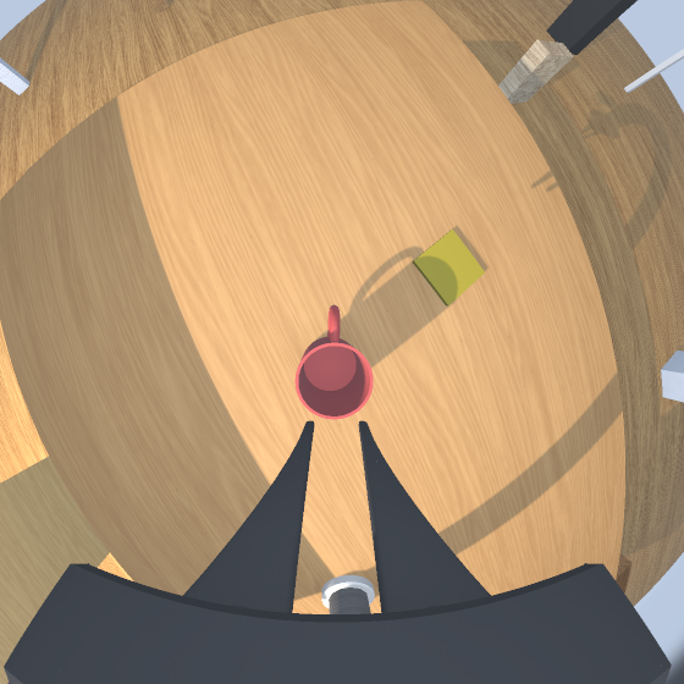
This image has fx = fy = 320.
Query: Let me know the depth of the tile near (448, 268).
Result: 15.6 inches, roughly.
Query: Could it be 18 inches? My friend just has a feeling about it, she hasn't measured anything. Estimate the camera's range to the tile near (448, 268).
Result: Looks like 15.6 inches.
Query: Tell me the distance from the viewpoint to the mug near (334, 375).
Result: Somewhere near 15.8 inches.
